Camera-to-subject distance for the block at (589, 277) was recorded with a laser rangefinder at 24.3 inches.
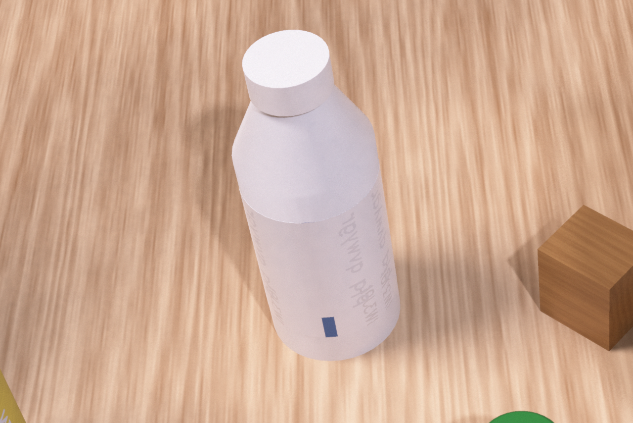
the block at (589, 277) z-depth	24.3 inches
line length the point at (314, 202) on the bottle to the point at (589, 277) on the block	4.9 inches
